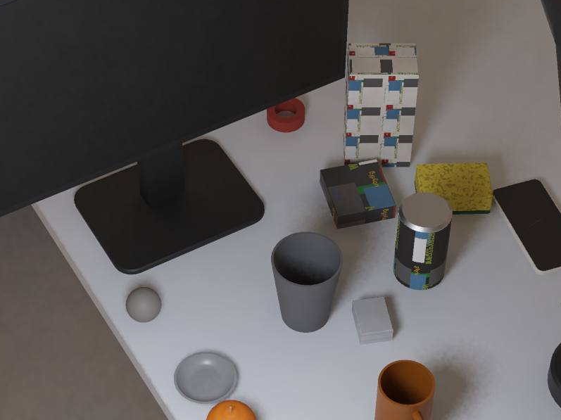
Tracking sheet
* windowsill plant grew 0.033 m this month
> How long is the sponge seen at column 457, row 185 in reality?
Around 0.1 m long.
